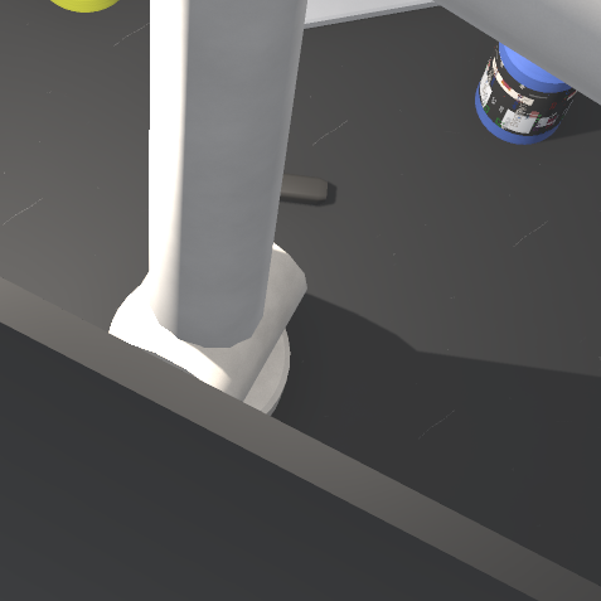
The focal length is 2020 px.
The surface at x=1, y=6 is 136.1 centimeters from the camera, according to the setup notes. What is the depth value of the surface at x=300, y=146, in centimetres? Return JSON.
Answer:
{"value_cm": 135}
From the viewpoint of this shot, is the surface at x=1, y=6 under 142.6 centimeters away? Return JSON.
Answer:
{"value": true}
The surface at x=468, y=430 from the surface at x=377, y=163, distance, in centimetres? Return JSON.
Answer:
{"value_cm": 19.3}
